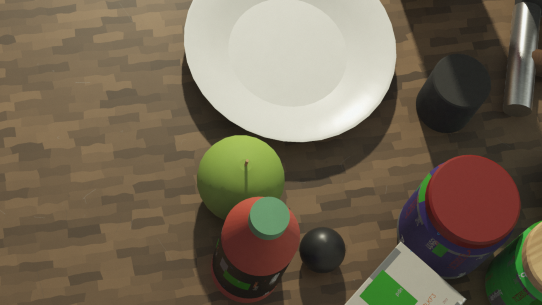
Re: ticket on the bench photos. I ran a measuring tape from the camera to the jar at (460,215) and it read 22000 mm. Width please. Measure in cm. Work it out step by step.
22000 mm can't be right, so I'll go by the picture.
Depth ≈ 94.3 cm
Opposite edges: (422, 182), (501, 245)
Size in the image = √((501 - 422)² + (245 - 182)²) = 101 px
Focal length ≈ 1140 px
Actual size = depth × size in the image / focal length = 94.3 × 101 / 1140 = 8.4 cm
